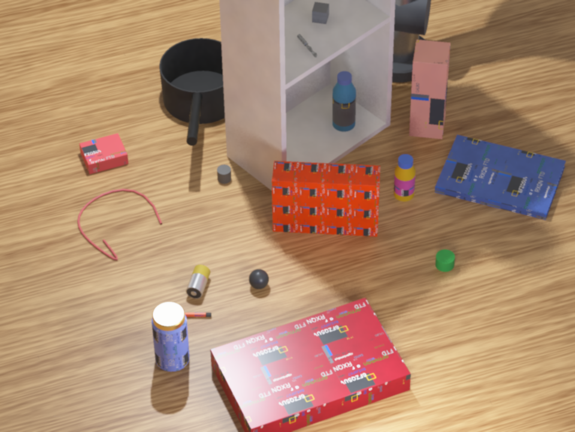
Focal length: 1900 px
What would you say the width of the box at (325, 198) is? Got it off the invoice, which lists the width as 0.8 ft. 0.8 ft
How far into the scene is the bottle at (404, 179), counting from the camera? 14.5 ft
